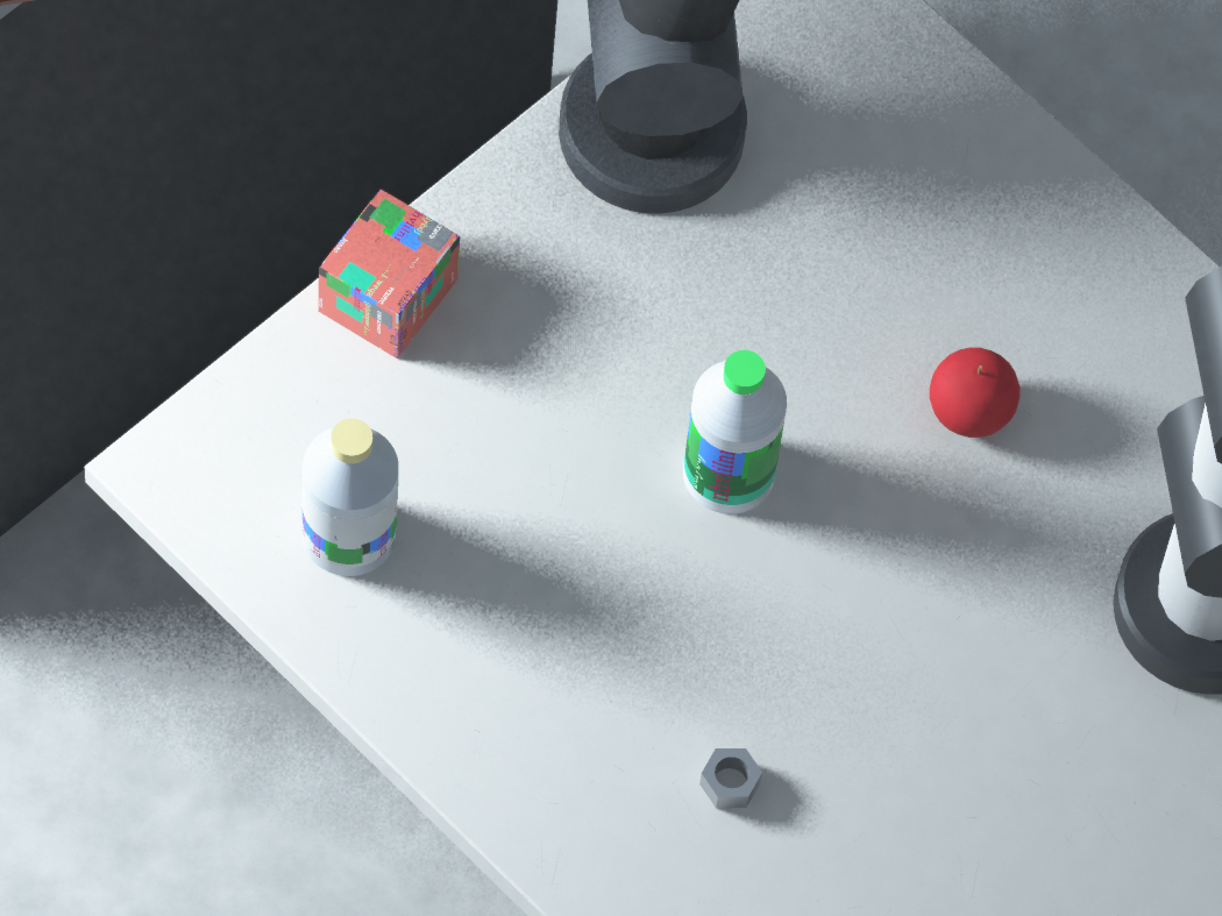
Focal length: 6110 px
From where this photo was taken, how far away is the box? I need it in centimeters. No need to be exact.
I'd estimate 454 cm.
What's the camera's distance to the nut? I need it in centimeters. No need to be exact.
Looks like 445 cm.
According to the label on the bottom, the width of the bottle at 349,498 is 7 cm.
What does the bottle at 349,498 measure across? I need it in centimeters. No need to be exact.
You said it's 7 cm.
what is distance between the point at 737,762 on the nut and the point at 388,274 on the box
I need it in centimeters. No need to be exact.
It comes to 47 cm.
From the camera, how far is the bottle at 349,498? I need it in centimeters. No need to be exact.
Depth: 453 cm.
